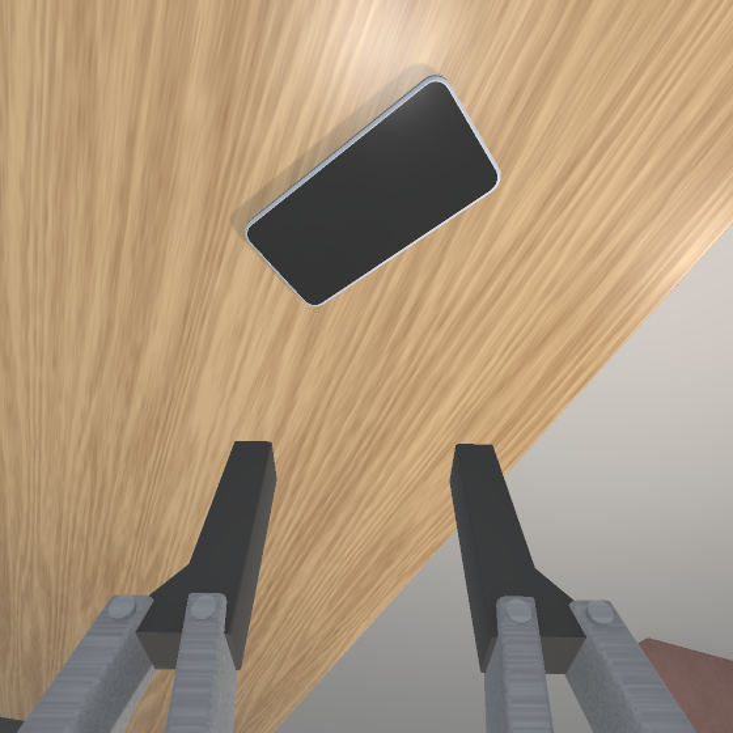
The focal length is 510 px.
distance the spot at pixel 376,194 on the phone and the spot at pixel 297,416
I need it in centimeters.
about 19.4cm
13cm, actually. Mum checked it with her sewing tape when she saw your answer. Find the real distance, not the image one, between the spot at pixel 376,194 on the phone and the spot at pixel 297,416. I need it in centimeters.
13cm
